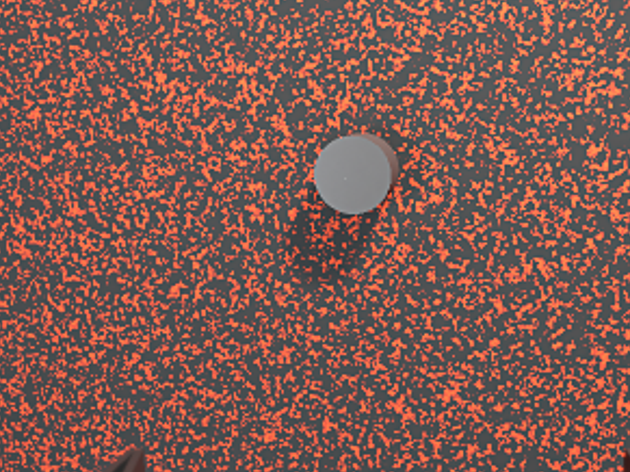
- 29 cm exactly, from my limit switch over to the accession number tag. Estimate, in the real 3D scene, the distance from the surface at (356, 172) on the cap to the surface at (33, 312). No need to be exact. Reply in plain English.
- Looks like 25 cm.
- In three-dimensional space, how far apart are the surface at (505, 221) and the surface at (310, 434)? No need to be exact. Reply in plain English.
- Close to 18 cm.
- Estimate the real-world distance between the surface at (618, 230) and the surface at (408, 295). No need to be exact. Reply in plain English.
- The distance is about 12 cm.
